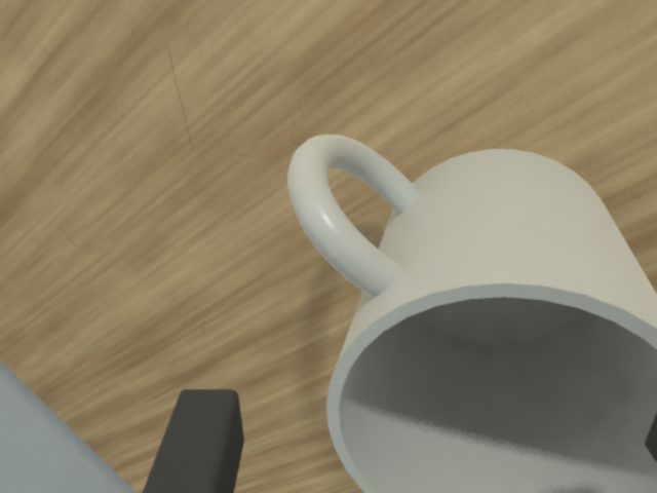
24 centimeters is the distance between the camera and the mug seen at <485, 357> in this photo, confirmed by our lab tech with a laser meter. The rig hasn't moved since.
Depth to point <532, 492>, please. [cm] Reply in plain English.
The camera is 17.3 centimeters from point <532, 492>.

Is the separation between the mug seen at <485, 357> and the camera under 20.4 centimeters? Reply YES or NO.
NO

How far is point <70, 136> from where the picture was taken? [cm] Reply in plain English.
Depth: 26.2 centimeters.

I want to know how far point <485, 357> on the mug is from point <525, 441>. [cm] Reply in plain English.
Straight line: 5.2 centimeters.

